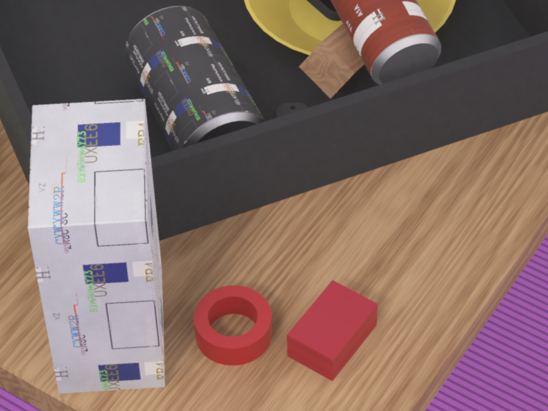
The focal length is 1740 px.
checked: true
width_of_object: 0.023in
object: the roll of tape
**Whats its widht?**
0.023in can't be right. It looks like about 1.9in.

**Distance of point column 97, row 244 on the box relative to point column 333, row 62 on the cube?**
11.6in.

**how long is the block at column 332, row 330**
2.3in.

